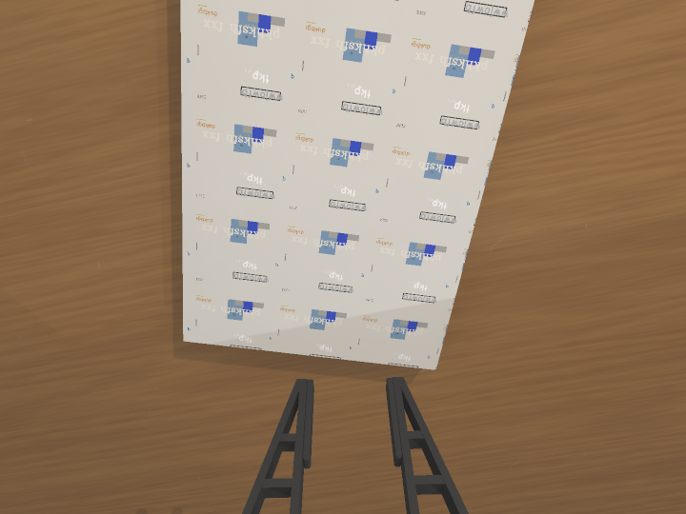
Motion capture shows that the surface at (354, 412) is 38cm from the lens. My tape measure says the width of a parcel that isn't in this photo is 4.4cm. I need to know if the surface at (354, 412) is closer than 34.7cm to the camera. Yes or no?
No
